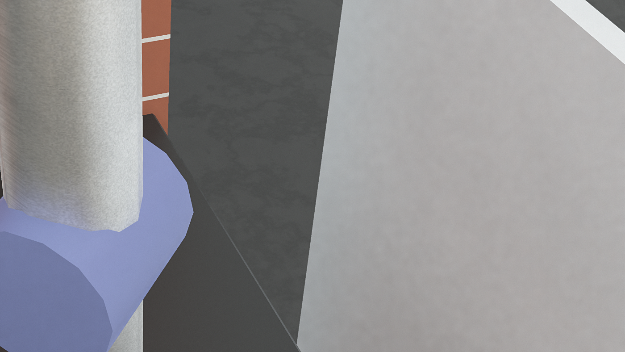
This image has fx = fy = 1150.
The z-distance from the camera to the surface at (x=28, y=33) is 363 mm.
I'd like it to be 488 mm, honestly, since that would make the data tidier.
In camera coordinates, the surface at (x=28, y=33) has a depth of 363 mm.
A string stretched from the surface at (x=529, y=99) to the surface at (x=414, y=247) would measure 200 mm.
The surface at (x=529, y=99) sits 671 mm from the camera.
